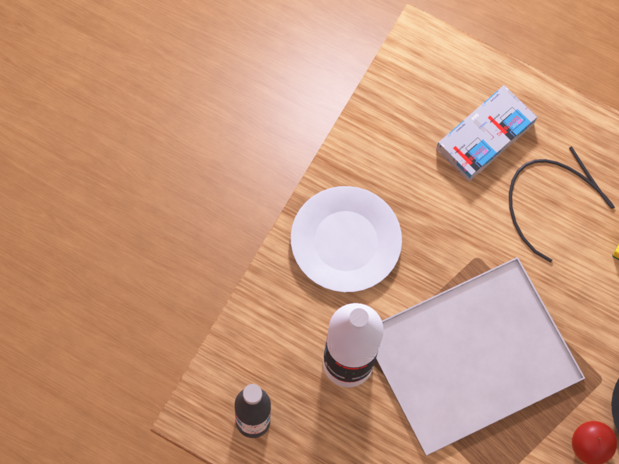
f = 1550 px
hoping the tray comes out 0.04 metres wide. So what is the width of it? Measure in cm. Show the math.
Depth ≈ 271.0 cm
Opposite edges: (393, 393), (550, 317)
Span in the image = √((550 - 393)² + (393 - 317)²) = 174 px
True span = depth · span in the image / focal length = 271.0 · 174 / 1550 = 30.4 cm
